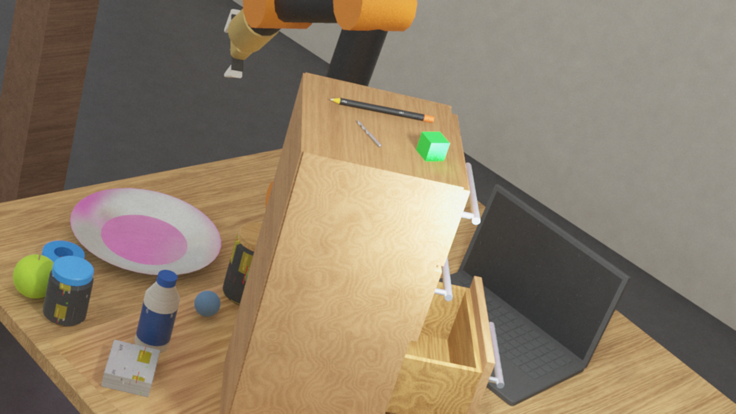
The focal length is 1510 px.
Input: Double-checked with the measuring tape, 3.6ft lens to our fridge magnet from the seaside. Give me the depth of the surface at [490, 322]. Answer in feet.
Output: 7.5ft
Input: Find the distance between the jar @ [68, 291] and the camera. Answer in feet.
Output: 7.6ft
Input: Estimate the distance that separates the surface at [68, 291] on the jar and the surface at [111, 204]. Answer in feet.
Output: 1.2ft
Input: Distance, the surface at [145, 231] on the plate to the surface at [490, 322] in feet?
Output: 2.2ft
